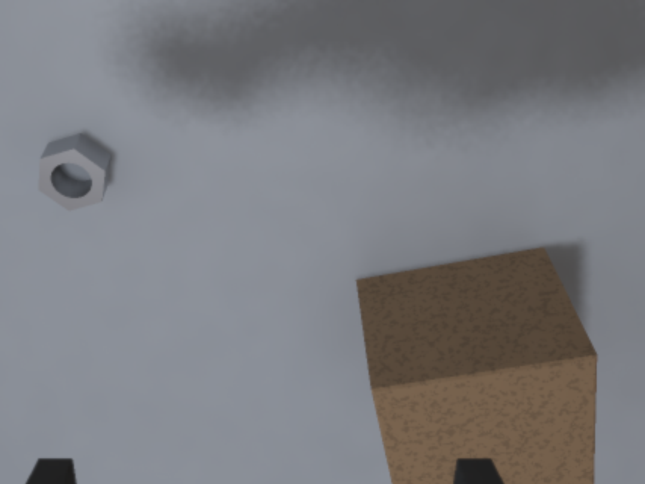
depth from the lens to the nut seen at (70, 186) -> 8.9 in.
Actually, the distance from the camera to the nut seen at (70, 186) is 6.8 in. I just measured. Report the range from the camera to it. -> 6.8 in.
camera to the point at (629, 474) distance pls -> 9.8 in.
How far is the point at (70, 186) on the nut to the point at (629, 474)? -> 7.7 in.
